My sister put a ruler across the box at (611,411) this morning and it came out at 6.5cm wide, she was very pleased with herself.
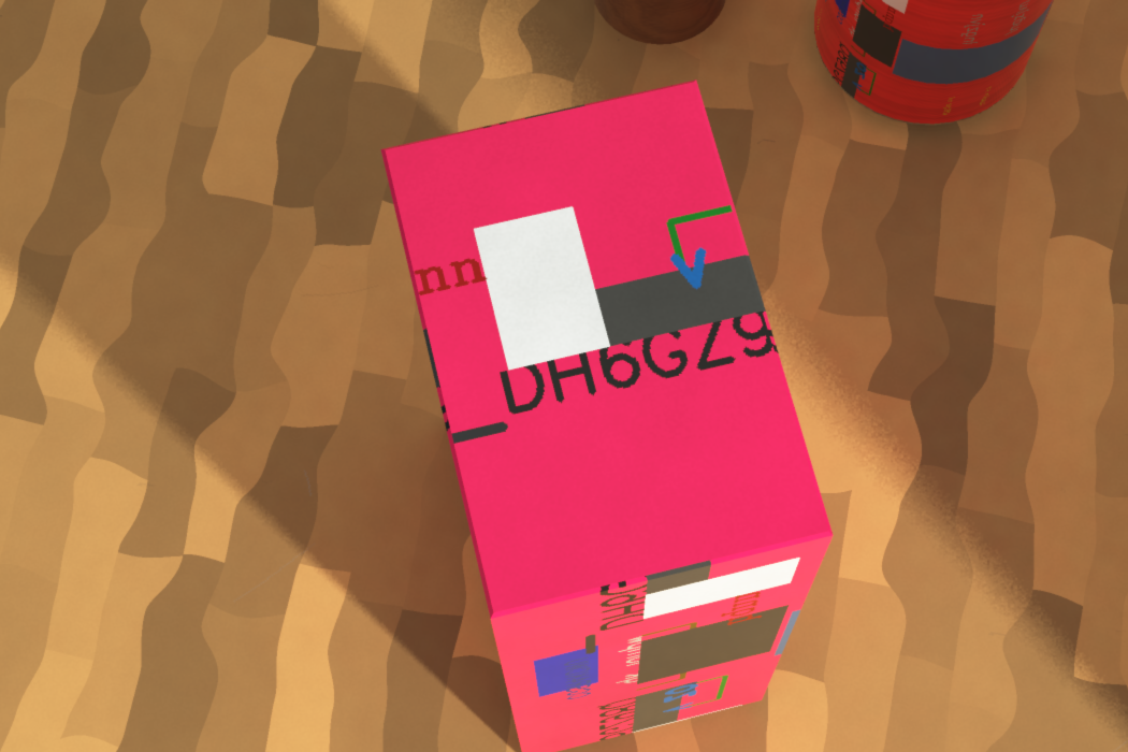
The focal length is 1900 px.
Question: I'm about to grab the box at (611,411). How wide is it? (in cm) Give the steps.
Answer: Actual size = 6.5 cm, as given
So the width is 6.5 cm.
